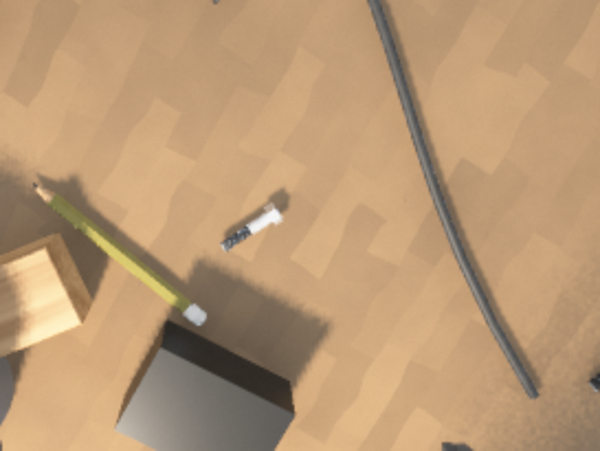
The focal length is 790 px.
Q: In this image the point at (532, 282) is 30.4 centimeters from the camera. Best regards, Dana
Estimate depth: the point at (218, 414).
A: ~27.7 centimeters
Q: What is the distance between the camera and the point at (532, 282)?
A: 30.4 centimeters
